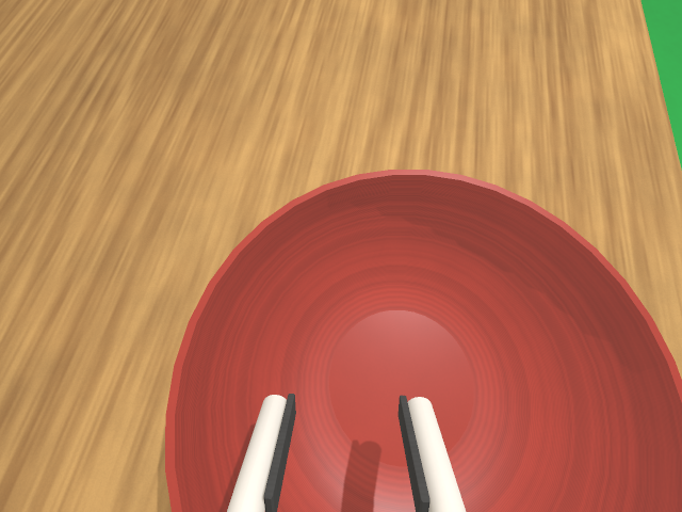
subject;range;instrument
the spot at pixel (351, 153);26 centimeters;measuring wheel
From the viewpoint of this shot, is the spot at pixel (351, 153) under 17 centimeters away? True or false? false
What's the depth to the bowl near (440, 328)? 21 centimeters
